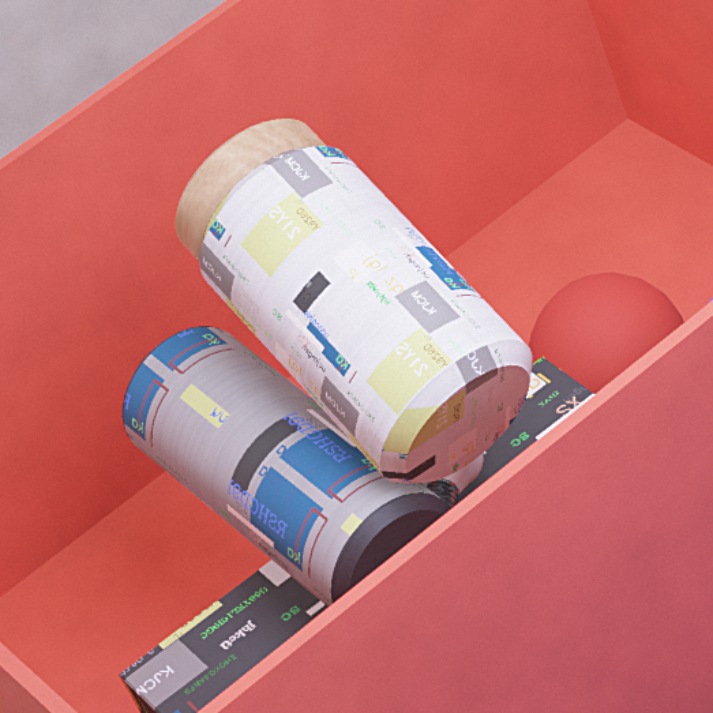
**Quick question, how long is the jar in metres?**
The span of the jar along its longest direction is 0.137 m.

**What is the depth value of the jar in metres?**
The range from the camera to the jar is 1.05 m.

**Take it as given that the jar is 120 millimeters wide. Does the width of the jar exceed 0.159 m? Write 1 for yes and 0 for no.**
0

